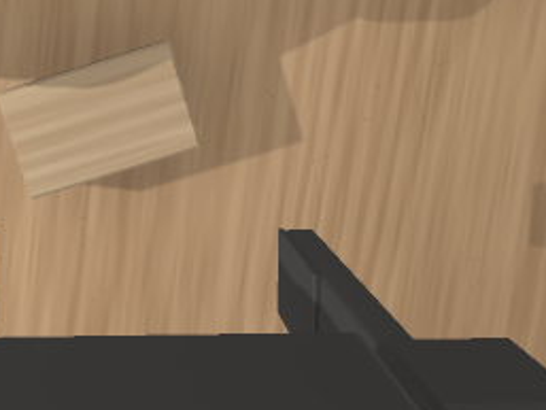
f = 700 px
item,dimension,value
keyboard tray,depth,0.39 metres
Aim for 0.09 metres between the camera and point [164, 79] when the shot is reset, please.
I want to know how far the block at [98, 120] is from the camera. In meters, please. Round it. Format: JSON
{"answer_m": 0.25}
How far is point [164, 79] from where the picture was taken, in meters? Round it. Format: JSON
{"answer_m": 0.25}
